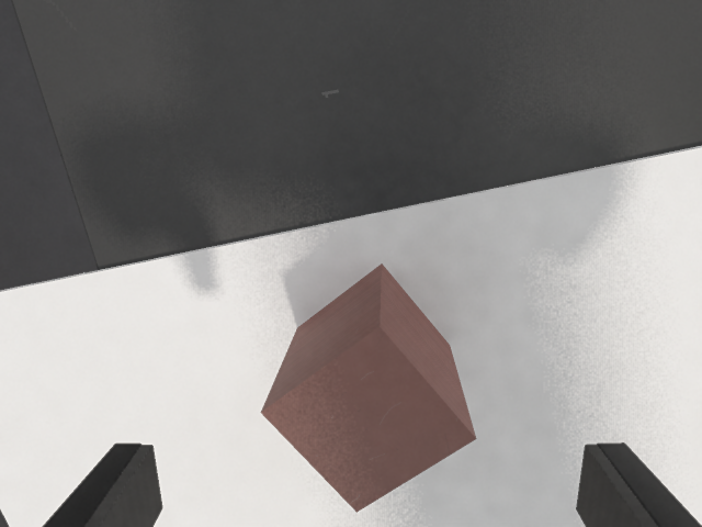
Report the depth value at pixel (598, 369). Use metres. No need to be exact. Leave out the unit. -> 0.15
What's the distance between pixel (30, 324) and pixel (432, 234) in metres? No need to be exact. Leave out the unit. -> 0.13
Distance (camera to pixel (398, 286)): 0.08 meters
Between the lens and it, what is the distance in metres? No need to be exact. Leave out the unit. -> 0.08
